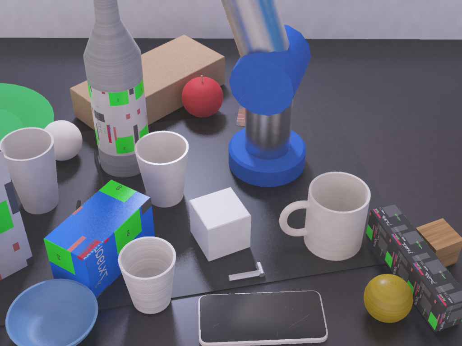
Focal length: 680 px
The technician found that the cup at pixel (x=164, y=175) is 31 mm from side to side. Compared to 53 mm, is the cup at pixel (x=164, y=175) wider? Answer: no
